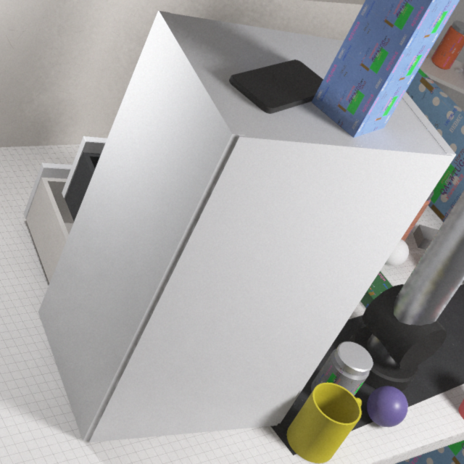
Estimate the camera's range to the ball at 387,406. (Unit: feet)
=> The distance between the lens and the ball at 387,406 is 5.4ft.
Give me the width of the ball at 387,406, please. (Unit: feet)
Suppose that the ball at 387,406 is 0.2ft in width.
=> The true width of the ball at 387,406 is 0.2ft.
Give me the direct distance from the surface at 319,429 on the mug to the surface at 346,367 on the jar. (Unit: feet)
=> The distance from the surface at 319,429 on the mug to the surface at 346,367 on the jar is 0.4ft.
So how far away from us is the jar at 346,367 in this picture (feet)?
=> The camera sees the jar at 346,367 at a depth of 5ft.
